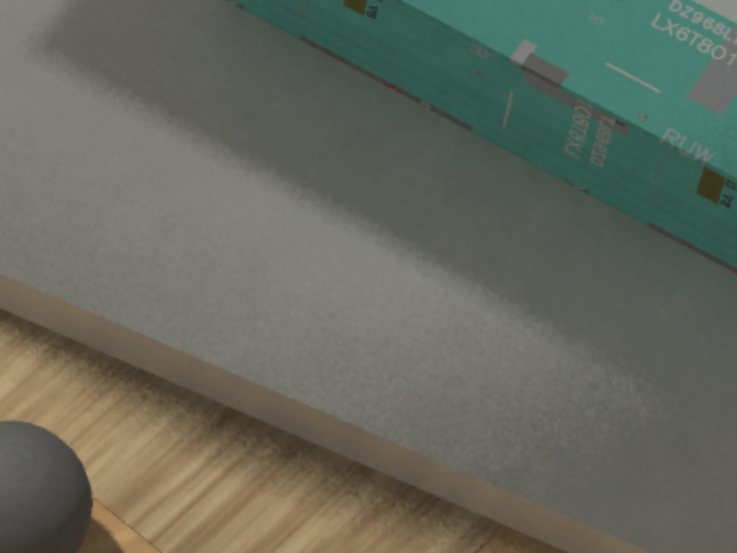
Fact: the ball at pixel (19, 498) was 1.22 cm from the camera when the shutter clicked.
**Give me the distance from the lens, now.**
Roughly 1.22 metres. The 1.22 cm figure must have the wrong number or unit.

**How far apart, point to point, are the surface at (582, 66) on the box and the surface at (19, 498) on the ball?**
0.18 metres.

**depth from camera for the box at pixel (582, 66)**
1.3 metres.

